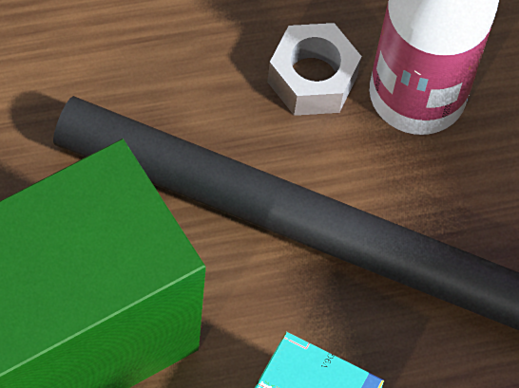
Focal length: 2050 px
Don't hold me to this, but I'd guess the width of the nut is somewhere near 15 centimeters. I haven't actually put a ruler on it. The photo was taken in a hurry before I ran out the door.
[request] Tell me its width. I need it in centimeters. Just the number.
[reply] 4
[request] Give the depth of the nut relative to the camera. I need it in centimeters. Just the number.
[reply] 99.6
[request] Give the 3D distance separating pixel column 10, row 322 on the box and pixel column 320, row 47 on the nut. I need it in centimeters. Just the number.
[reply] 24.4
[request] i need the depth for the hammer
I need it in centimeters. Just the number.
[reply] 94
